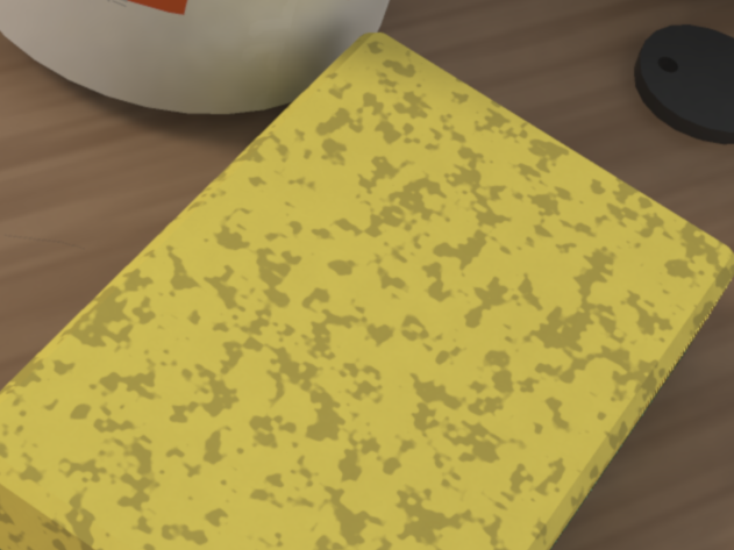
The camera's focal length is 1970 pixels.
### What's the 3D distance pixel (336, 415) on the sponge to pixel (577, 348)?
roughly 4 cm

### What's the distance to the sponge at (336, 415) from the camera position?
roughly 27 cm

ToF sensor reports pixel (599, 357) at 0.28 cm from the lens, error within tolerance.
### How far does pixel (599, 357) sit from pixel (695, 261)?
roughly 3 cm

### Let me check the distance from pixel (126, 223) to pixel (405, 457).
roughly 7 cm

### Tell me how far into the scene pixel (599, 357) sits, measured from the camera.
I think there's been a mix-up: it looks like 29 cm, not 0.28 cm.

